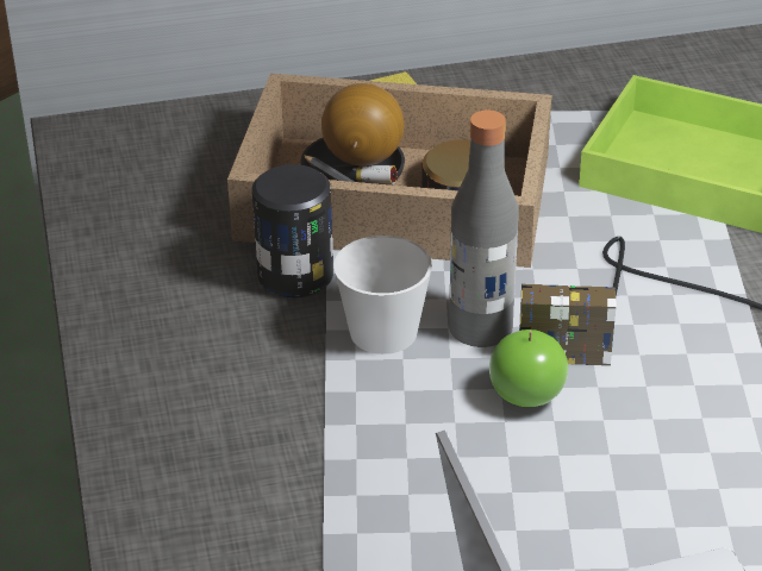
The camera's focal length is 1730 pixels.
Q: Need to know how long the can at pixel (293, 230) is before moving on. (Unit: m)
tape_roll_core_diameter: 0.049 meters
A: 0.13 meters
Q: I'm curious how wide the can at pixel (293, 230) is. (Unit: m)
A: 0.07 meters
